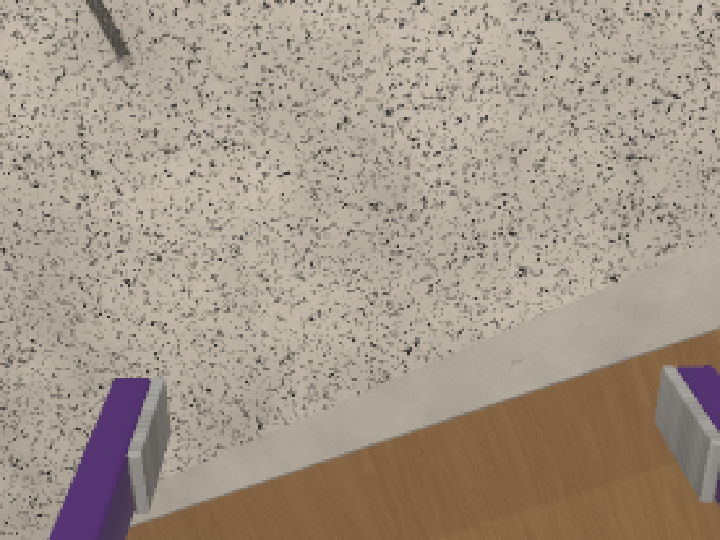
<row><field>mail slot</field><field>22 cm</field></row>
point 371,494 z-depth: 144 cm
